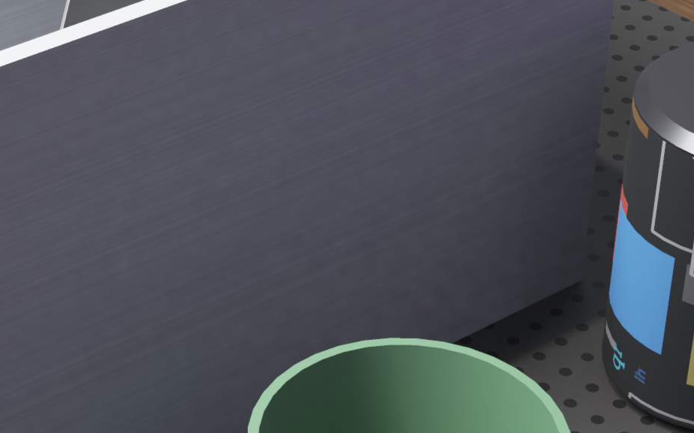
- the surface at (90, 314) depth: 660 mm.
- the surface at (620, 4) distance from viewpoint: 971 mm.
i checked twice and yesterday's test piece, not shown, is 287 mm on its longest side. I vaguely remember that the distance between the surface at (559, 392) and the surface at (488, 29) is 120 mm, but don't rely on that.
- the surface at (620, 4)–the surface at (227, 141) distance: 350 mm.
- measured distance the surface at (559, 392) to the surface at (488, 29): 128 mm.
